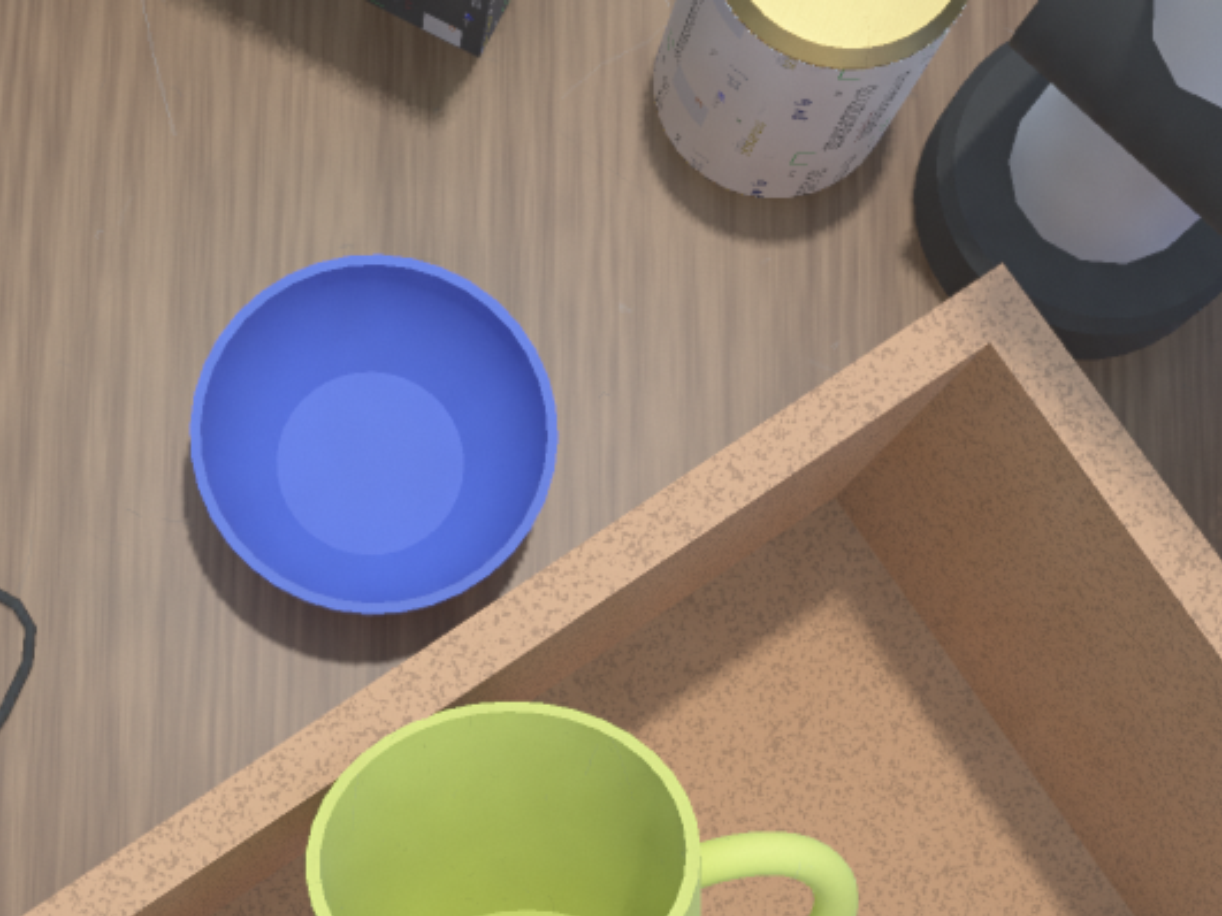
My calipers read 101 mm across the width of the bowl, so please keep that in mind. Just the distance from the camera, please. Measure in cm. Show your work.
Physical size = 10.1 cm, as given
Edges: (192, 434), (555, 434)
Apparent size = 555 − 192 = 363 px
Focal length ≈ 2400 px
Distance = focal length × physical size ÷ apparent size = 2400 × 10.1 ÷ 363 = 66.8 cm
